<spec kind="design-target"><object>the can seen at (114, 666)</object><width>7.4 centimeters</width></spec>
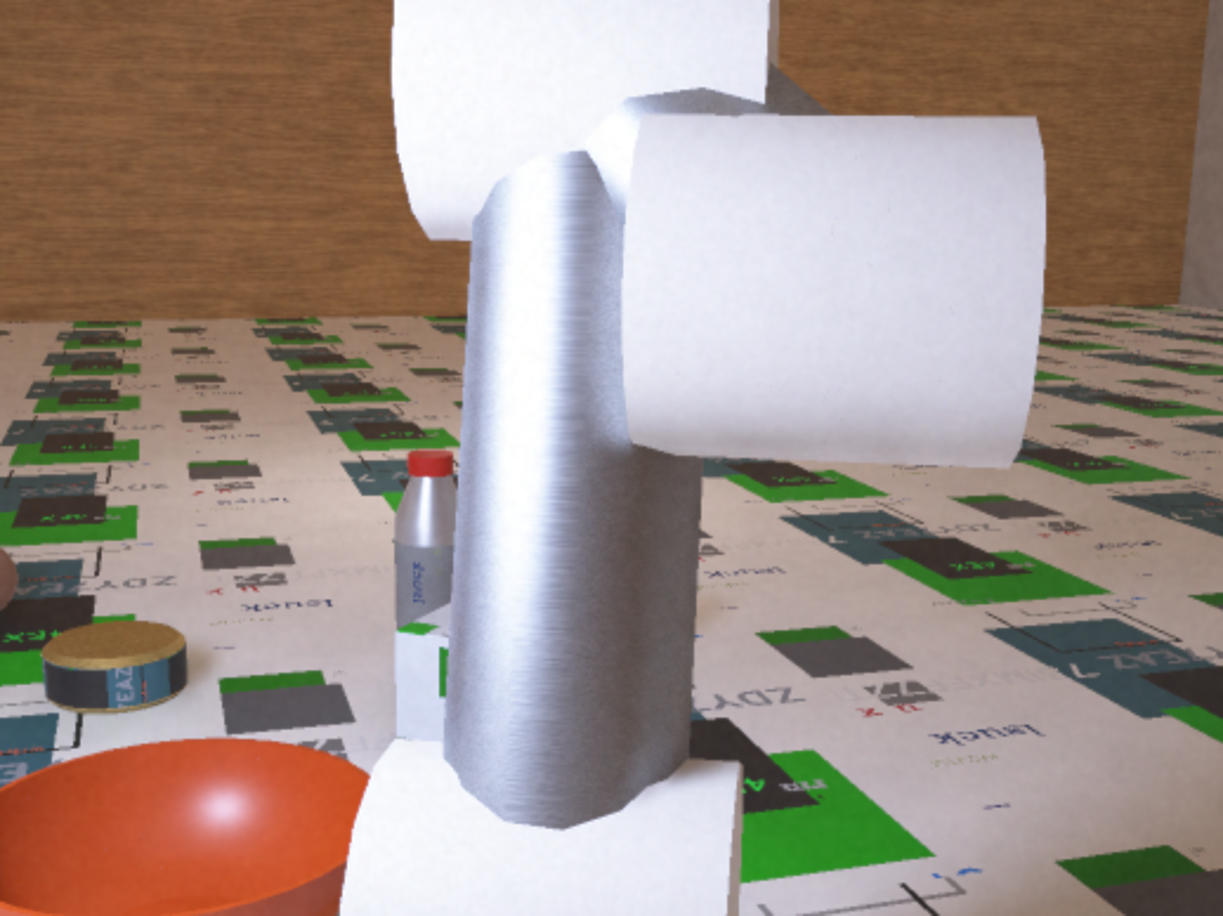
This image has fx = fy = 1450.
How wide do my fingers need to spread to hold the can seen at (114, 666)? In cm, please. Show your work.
Distance from the camera: about 88.5 cm
Edge pixels: (43, 668), (187, 668)
Span in the image = 187 - 43 = 144 px
Physical span = distance from the camera * span in the image / focal length = 88.5 * 144 / 1450 = 8.8 cm
